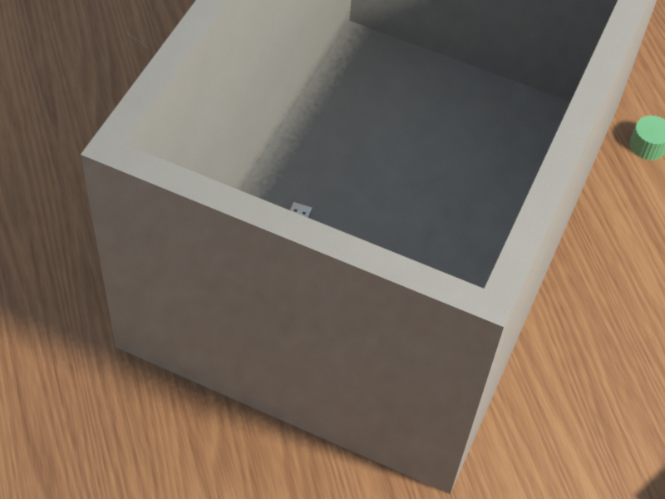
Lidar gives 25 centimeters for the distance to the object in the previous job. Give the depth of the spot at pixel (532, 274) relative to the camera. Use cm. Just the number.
57.6

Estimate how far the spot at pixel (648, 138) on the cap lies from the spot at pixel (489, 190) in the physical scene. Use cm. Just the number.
10.7

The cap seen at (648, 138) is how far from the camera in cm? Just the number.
77.8

